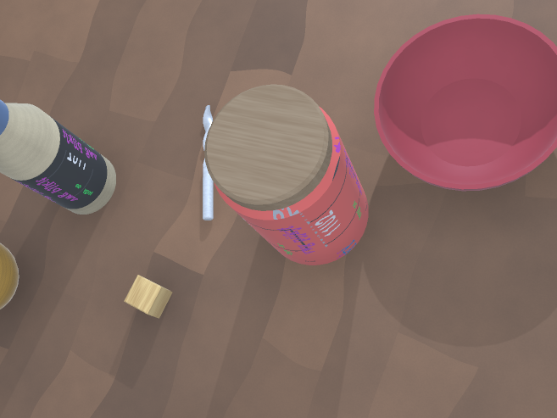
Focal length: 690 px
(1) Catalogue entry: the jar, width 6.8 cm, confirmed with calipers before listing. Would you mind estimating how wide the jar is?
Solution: 6.8 cm
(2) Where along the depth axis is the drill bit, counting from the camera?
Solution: 50.7 cm
